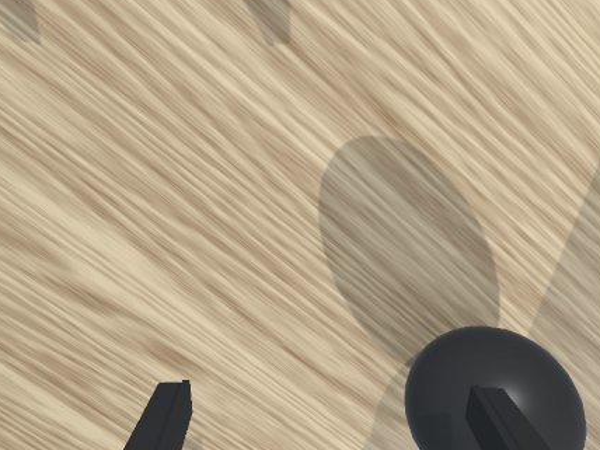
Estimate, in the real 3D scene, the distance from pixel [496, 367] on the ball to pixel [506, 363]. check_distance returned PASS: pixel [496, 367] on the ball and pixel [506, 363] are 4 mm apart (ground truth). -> 4 mm
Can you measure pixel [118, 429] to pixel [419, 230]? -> 180 mm
